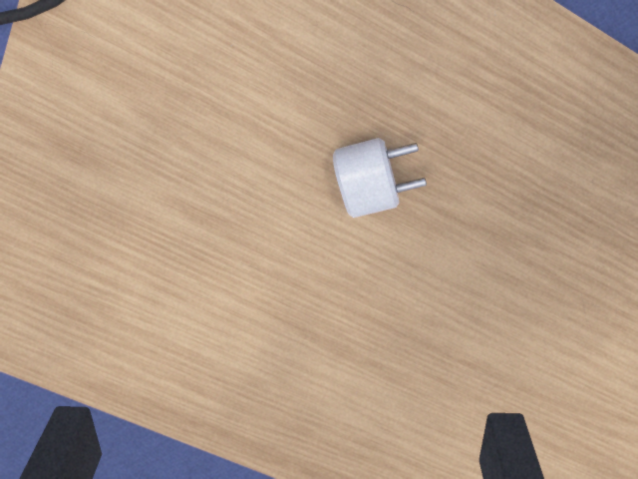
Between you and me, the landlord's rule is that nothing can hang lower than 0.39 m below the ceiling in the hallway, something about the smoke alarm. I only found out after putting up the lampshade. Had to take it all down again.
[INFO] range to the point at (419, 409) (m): 0.41
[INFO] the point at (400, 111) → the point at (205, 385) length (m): 0.22
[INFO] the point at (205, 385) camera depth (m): 0.4
